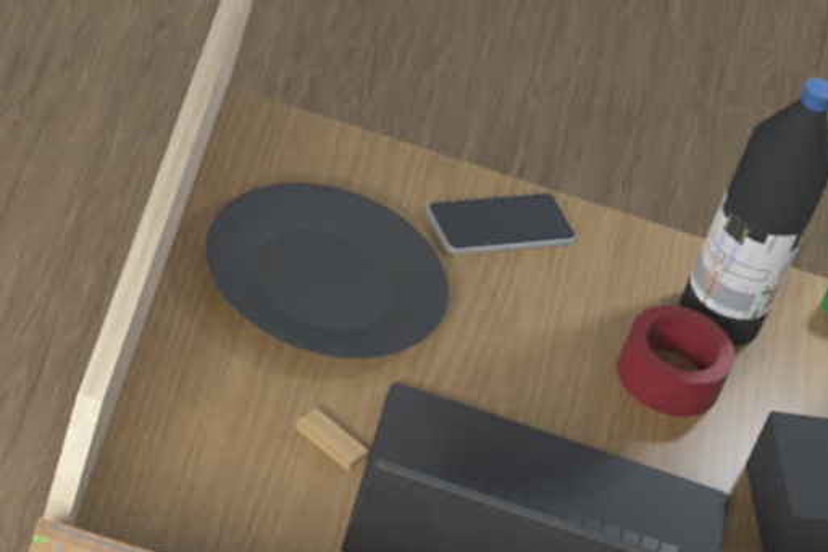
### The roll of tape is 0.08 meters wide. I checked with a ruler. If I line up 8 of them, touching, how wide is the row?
0.64 meters

